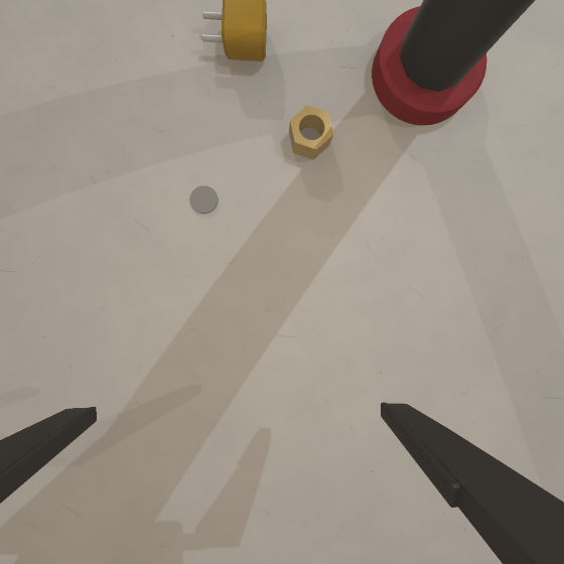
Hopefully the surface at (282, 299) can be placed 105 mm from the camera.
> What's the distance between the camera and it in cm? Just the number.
22.2
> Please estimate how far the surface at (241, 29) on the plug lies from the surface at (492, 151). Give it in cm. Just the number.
23.5
